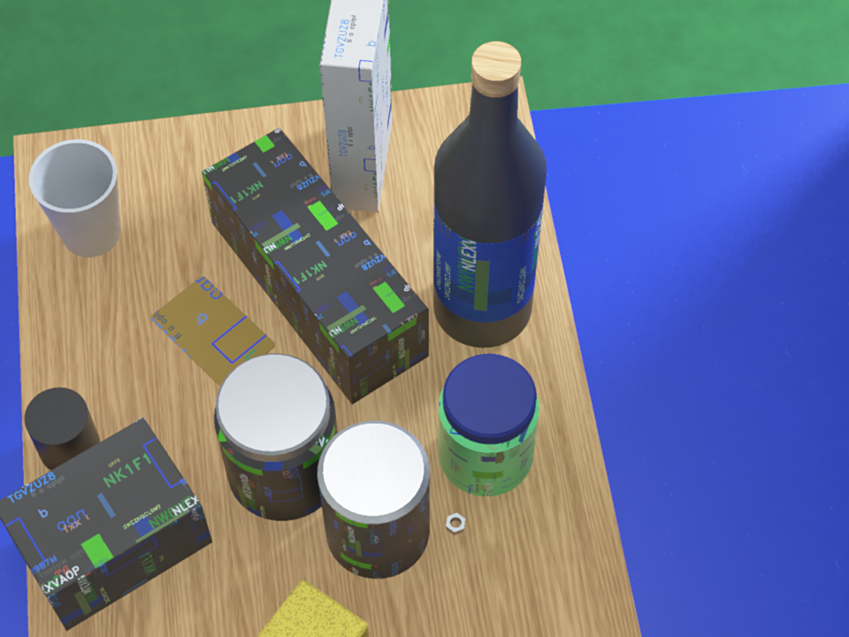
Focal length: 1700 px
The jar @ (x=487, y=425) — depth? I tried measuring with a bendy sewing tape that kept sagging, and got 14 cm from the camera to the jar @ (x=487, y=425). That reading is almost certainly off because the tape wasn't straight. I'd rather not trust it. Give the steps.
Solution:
True size ≈ 6.7 cm
Opposite edges: (439, 423), (537, 426)
Apparent size = √((537 - 439)² + (426 - 423)²) = 98 px
Depth = focal length · true size / apparent size = 1700 · 6.7 / 98 = 116.2 cm
